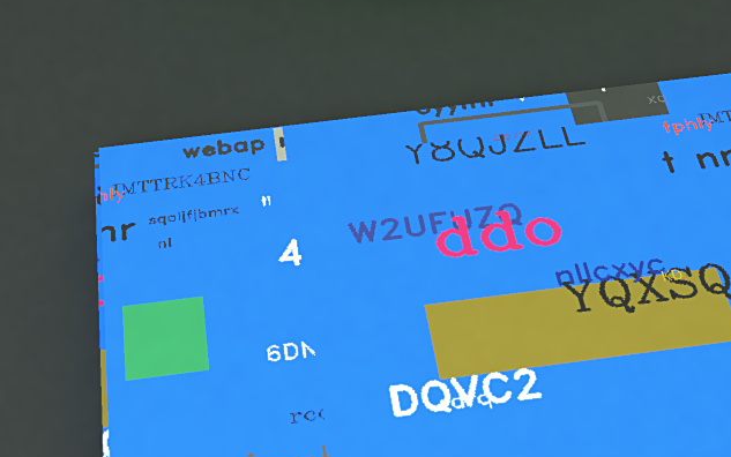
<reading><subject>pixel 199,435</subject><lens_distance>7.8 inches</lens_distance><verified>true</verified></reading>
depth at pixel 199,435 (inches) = 7.8
